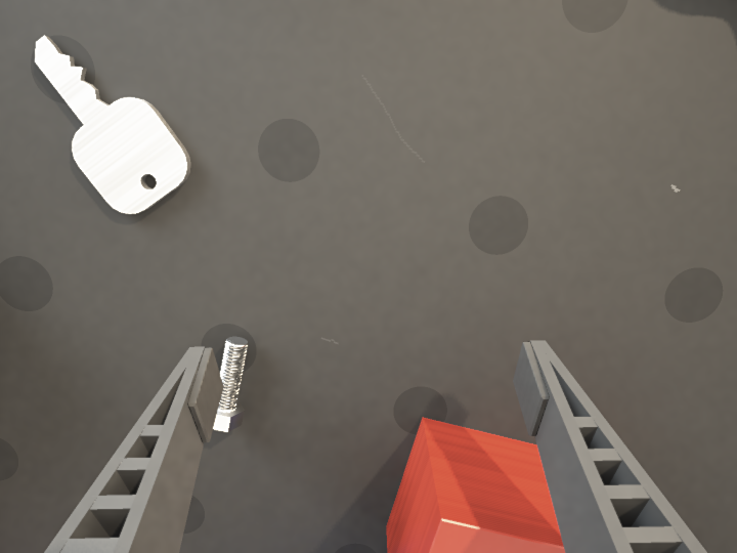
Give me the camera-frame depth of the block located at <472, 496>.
4.7 in
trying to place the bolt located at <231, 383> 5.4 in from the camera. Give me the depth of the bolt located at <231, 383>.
5.5 in
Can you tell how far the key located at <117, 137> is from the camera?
5 in
